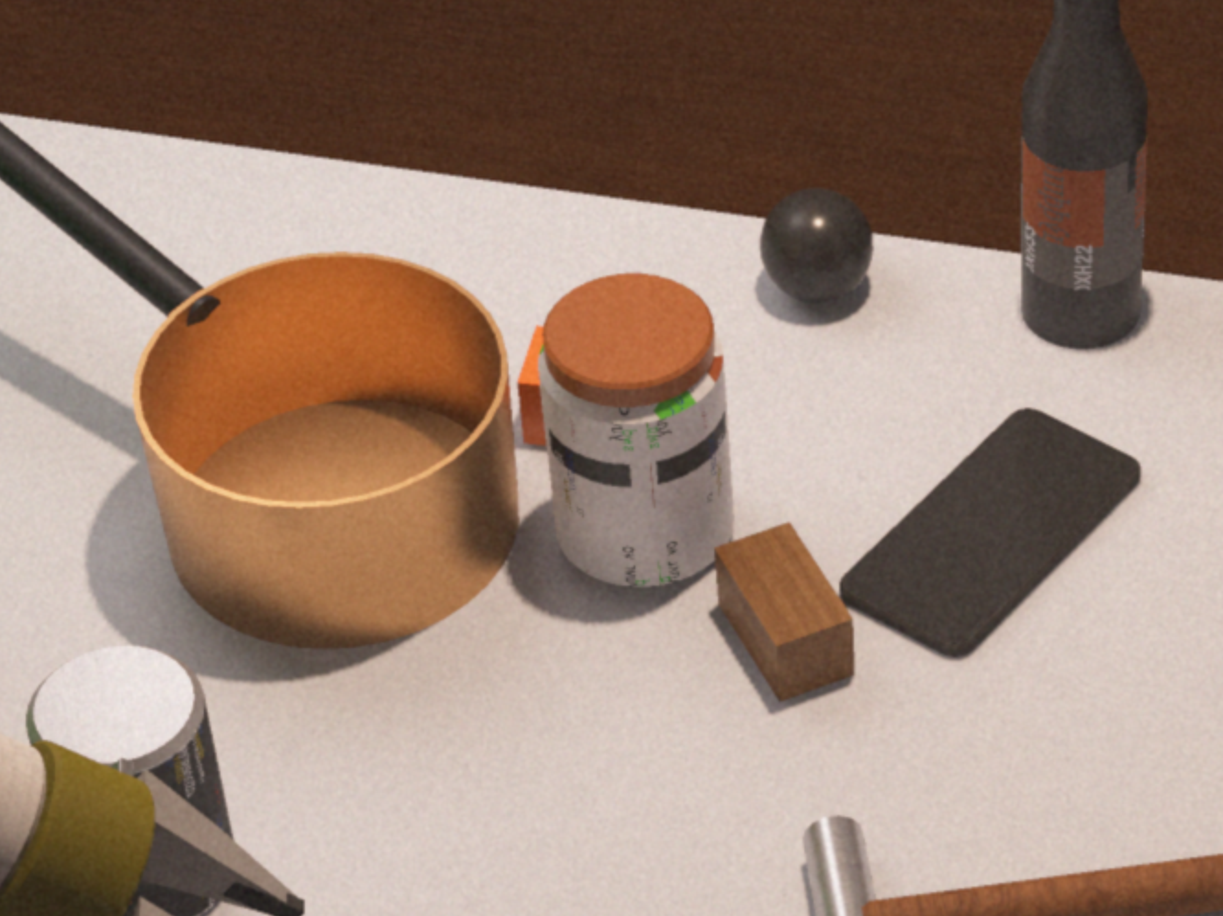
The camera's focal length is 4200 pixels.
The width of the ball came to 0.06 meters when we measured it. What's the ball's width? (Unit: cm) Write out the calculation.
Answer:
True size ≈ 6.0 cm (your figure)
Answer: 6.0 cm
